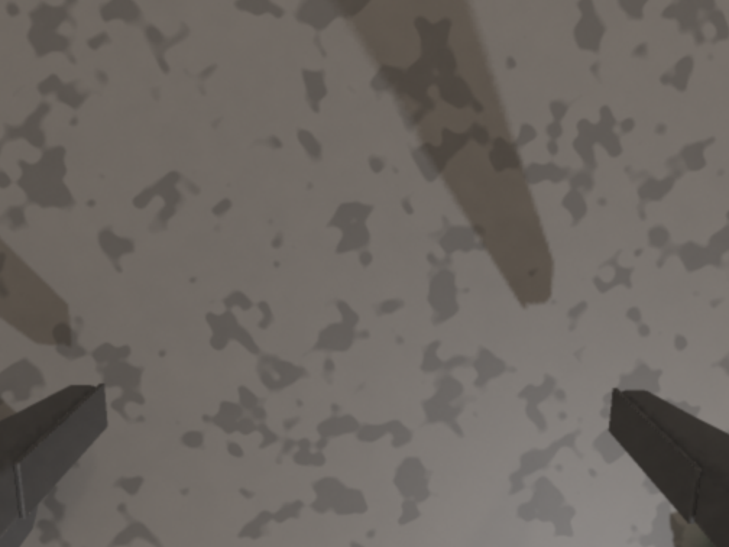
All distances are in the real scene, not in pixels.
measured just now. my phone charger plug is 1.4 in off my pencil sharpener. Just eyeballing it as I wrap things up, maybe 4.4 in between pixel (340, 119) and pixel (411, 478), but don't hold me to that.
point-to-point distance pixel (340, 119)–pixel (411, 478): 3.3 in.
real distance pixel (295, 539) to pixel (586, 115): 4.6 in.
